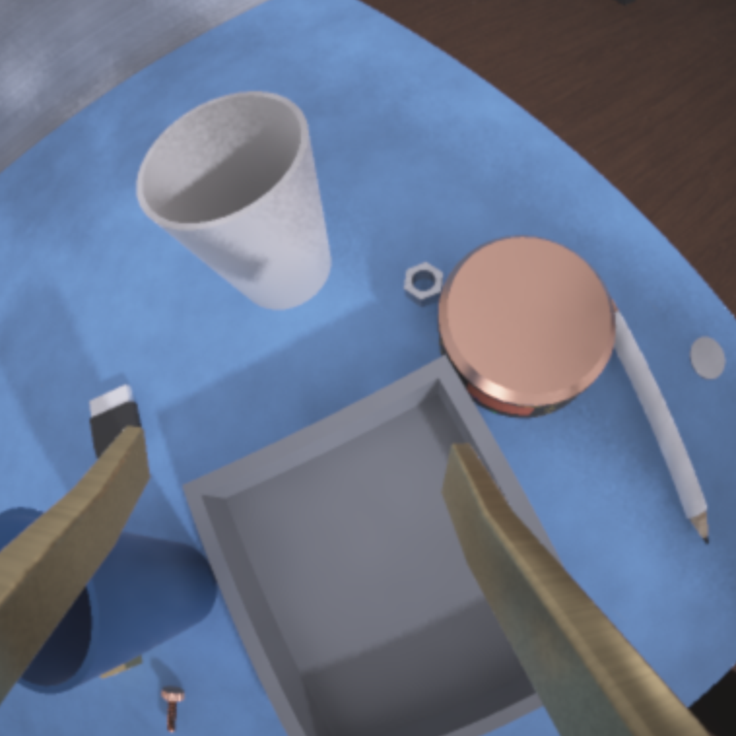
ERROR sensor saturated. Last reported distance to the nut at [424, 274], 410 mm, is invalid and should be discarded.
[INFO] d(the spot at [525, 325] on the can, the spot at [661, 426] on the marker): 88 mm.
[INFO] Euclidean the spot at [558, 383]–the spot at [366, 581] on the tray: 123 mm.
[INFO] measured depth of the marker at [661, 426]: 202 mm.
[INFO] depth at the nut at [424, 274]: 251 mm.
